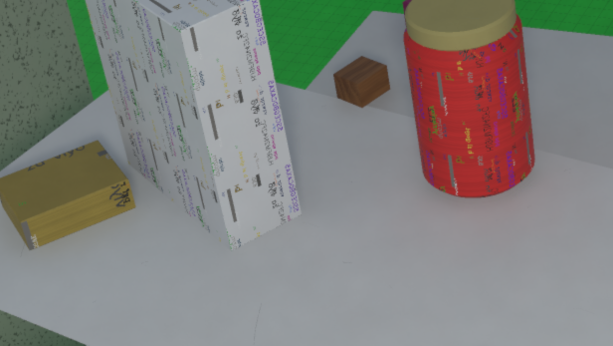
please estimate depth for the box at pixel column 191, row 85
108.4 cm

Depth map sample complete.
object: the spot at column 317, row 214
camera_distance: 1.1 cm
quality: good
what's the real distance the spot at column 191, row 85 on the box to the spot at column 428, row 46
16.3 cm

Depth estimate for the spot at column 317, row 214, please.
That 1.1 cm doesn't fit this picture. I'd estimate 118.1 cm.

